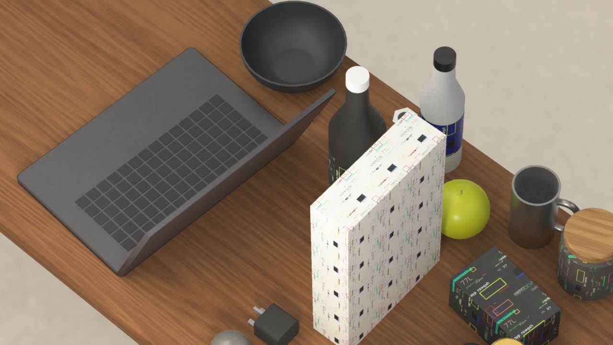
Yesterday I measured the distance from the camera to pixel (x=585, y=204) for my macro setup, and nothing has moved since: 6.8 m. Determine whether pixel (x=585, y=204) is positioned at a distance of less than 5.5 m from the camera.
no
